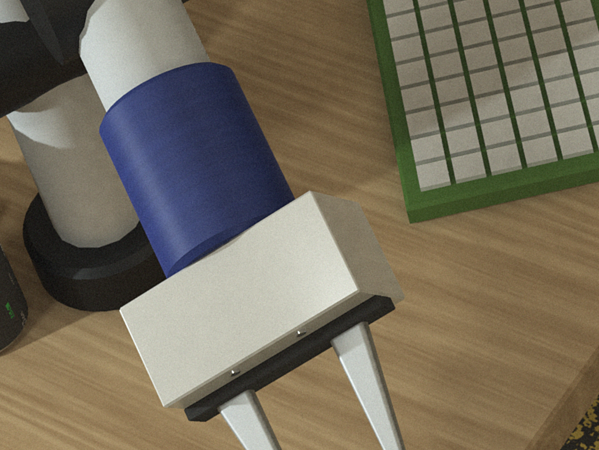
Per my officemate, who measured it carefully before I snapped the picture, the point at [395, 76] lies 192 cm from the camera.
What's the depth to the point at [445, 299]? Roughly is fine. about 180 cm
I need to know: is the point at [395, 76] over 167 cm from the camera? yes
